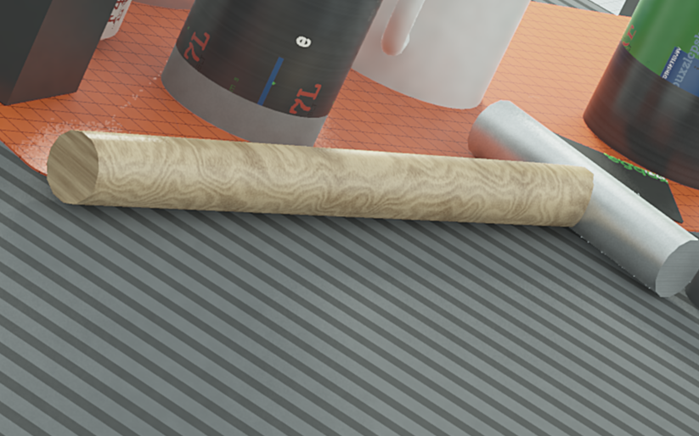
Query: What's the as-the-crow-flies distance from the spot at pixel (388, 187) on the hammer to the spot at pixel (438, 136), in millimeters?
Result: 153 millimetres or so.
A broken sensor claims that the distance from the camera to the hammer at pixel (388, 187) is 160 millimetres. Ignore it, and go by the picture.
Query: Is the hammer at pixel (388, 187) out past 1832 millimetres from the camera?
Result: No.
